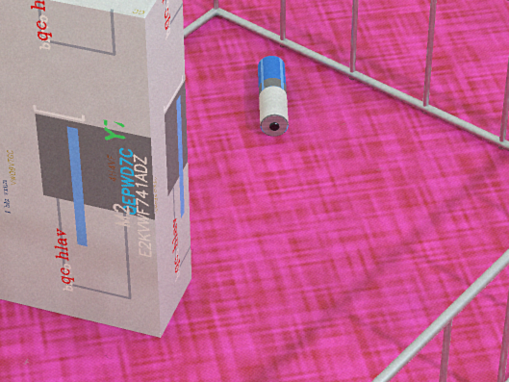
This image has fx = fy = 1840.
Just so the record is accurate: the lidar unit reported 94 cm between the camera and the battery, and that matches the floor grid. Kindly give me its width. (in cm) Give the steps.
Depth ~ 94.0 cm, as given
Endpoints: (259, 96), (285, 95)
Span in pixels = sqrt((285 - 259)**2 + (96 - 95)**2) = 26 px
True span = depth * span in pixels / focal length = 94.0 * 26 / 1840 = 1.3 cm
